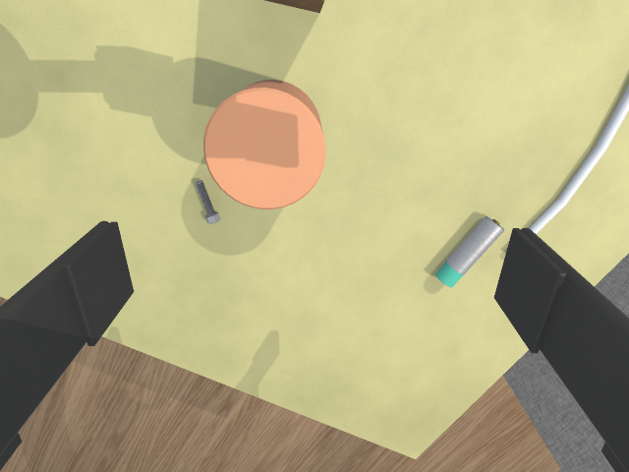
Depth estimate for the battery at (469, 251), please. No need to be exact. 25 cm
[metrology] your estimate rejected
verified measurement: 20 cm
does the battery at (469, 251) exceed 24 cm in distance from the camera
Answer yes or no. No
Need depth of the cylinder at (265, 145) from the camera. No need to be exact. 14 cm
